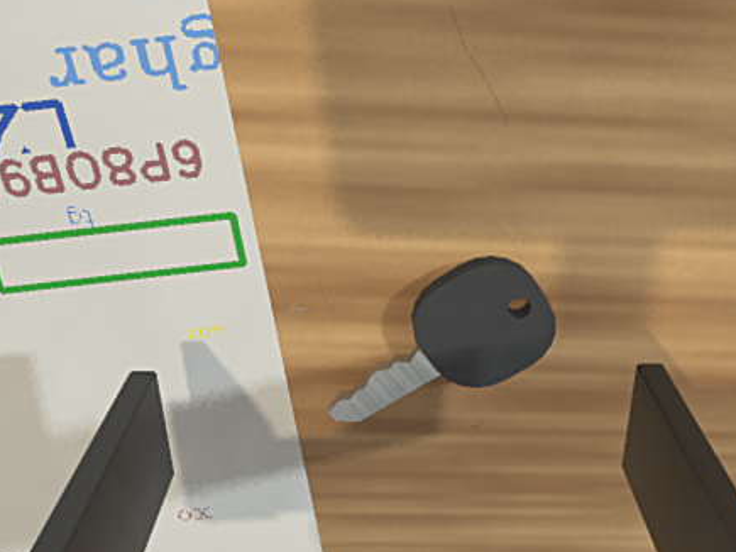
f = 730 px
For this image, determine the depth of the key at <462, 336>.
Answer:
12.4 cm, roughly.
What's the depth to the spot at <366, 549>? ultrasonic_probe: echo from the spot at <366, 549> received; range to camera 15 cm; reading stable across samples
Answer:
That's given as 15 cm.
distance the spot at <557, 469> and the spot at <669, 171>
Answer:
I get 6.2 cm.
